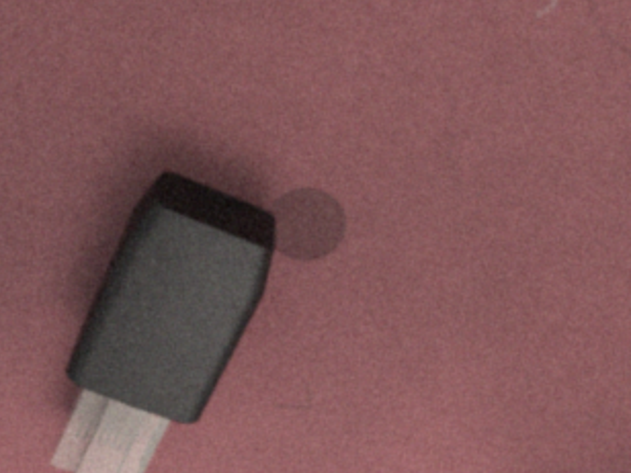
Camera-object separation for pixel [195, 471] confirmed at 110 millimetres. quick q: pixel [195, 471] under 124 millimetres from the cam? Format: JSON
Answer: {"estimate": true}
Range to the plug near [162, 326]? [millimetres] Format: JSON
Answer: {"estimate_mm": 90}
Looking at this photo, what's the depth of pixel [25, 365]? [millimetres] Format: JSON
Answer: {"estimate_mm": 103}
